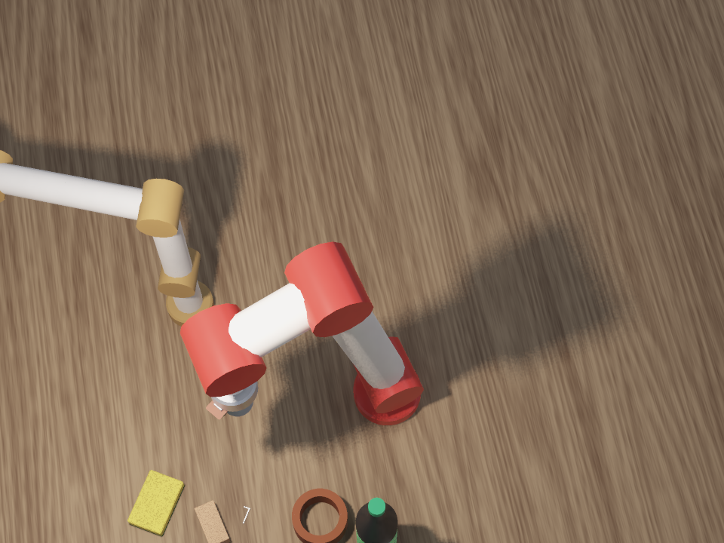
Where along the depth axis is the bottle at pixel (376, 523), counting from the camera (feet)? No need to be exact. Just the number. 8
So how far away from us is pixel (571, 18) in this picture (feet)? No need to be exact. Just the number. 10
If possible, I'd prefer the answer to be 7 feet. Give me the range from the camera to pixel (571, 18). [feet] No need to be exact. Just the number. 10
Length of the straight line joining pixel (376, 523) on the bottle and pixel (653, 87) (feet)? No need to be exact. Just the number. 4
